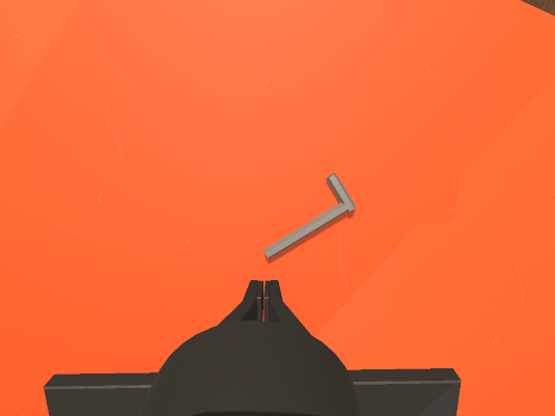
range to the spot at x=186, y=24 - 15.5 centimeters
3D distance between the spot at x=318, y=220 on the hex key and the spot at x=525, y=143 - 10.9 centimeters
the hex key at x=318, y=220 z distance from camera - 16.9 centimeters
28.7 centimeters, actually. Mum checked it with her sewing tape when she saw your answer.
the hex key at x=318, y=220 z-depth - 28.7 centimeters
